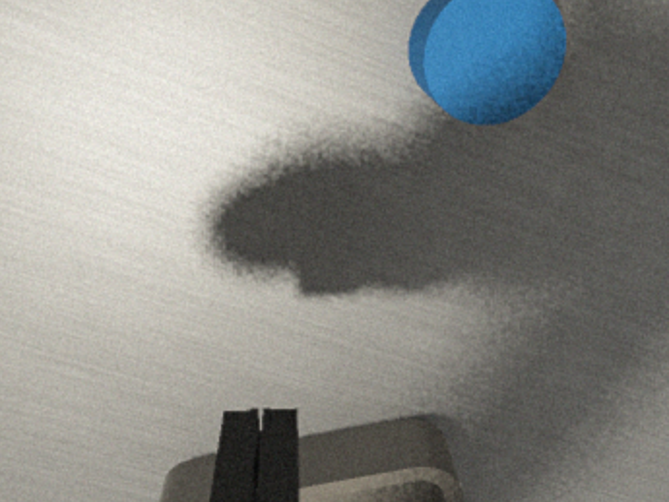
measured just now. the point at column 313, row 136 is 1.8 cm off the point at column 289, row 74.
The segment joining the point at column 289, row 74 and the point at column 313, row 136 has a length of 1.8 cm.
